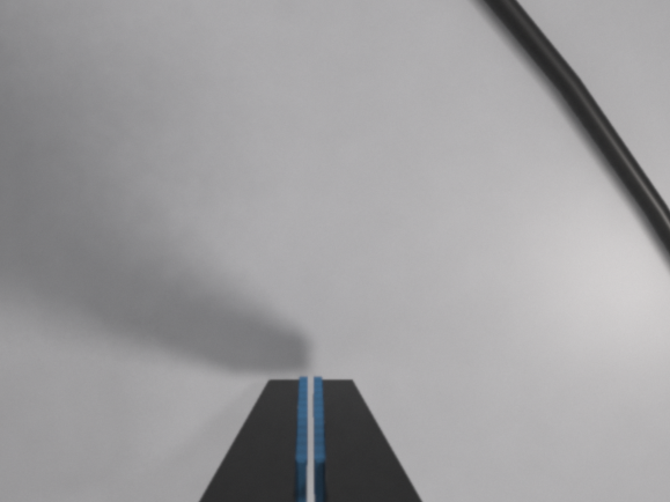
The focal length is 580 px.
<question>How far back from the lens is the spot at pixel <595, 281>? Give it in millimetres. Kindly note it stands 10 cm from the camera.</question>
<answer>100</answer>
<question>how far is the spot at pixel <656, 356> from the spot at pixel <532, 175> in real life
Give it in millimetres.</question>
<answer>41</answer>
